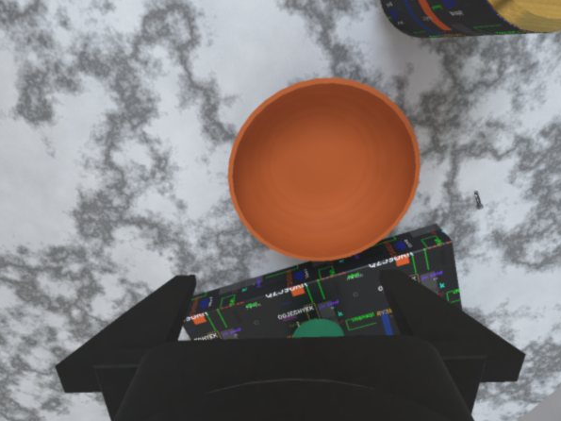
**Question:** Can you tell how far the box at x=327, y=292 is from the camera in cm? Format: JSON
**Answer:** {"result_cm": 28.2}

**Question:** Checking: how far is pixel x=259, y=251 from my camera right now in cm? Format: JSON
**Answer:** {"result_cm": 29.9}

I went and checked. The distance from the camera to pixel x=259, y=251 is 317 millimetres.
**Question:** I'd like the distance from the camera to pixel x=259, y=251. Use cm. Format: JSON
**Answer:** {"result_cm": 31.7}

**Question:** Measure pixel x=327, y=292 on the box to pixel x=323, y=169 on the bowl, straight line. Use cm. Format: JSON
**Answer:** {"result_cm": 10.2}

